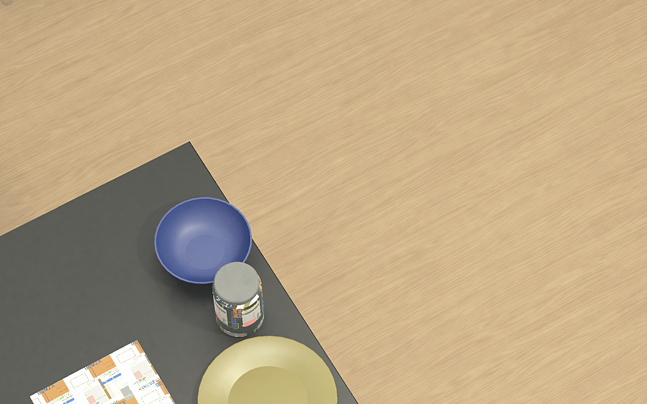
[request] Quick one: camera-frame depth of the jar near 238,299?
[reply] About 3.59 metres
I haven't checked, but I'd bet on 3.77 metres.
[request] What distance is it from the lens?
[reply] About 3.59 metres
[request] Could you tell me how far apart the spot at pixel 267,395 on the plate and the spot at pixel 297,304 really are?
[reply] About 1.02 metres
